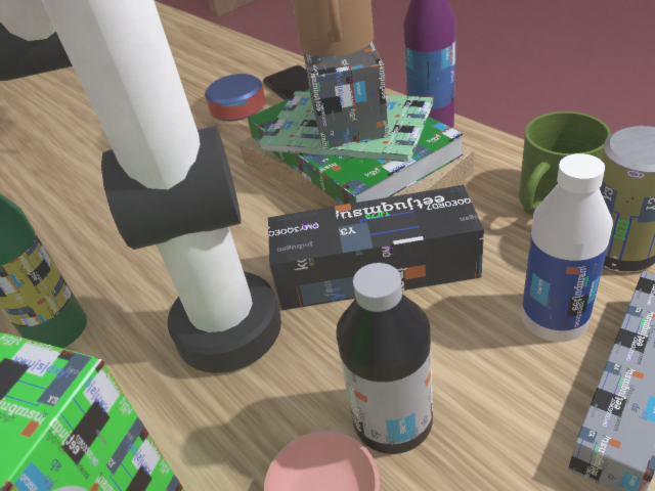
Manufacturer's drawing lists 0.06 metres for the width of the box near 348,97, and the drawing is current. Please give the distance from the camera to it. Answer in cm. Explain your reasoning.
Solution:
True size = 6.0 cm, as given
Edge pixels: (311, 101), (384, 88)
Size in pixels = sqrt((384 - 311)^2 + (101 - 88)^2) = 74 px
Focal length: about 600 px
Distance = focal length * true size / size in pixels = 600 * 6.0 / 74 = 48.6 cm
